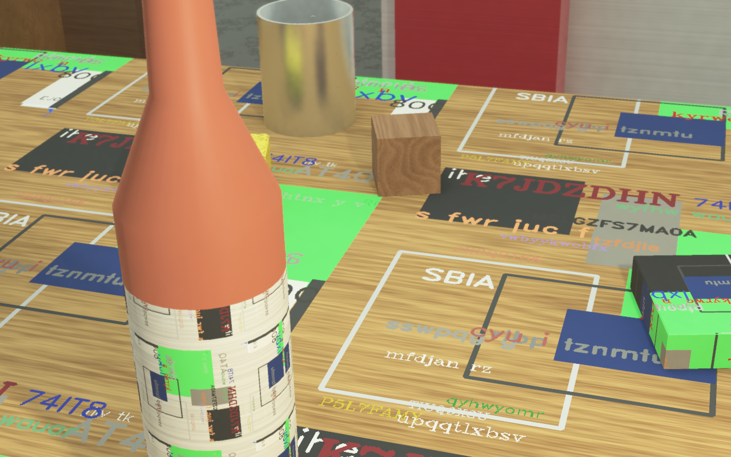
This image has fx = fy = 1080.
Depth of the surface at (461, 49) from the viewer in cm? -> 205.7
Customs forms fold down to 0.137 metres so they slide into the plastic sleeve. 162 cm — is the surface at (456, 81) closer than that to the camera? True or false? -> false
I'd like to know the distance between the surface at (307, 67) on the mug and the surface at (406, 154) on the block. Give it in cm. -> 16.3
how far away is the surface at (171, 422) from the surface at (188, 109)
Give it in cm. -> 15
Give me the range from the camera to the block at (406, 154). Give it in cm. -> 90.2
